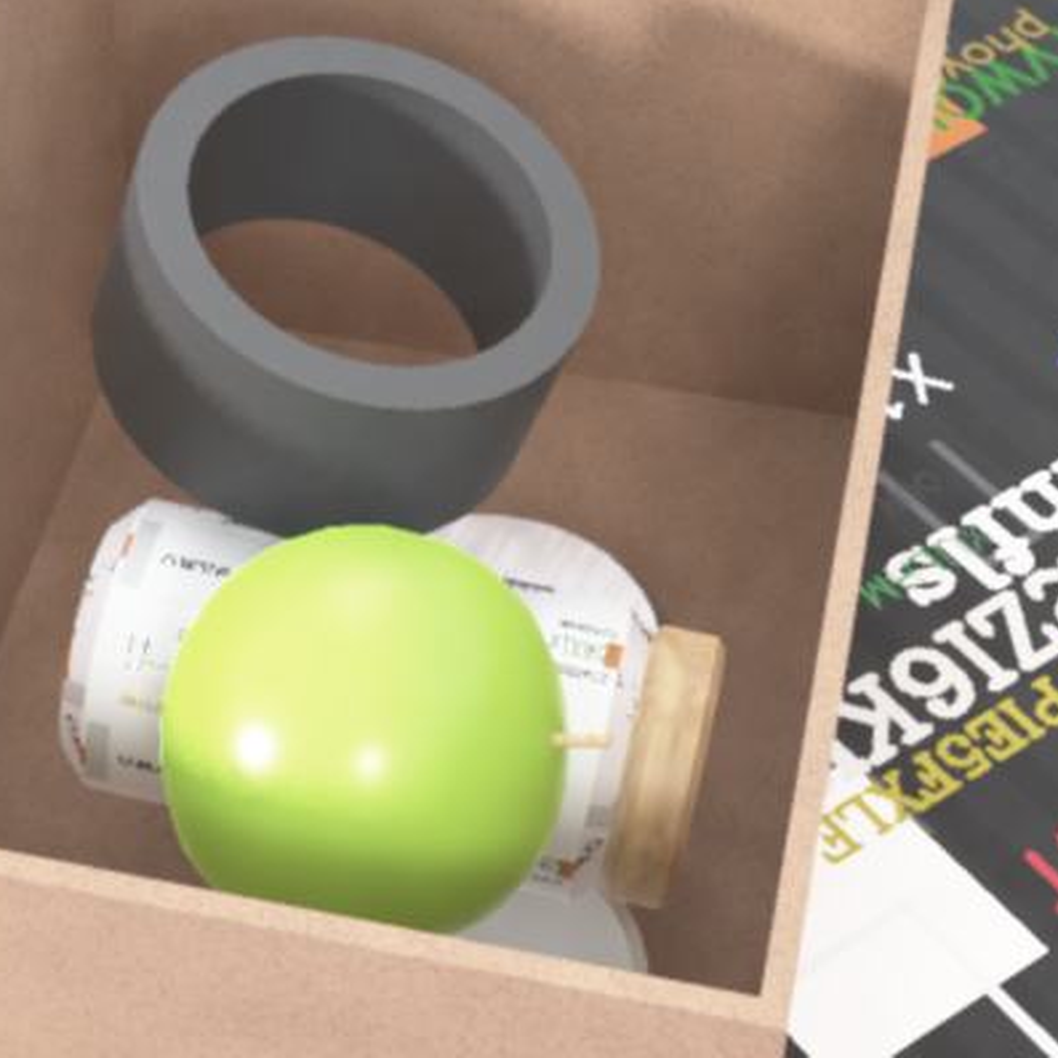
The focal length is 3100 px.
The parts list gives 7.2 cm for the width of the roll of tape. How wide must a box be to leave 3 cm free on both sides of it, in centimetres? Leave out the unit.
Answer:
13.2
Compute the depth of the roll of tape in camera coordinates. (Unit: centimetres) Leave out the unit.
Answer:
51.9
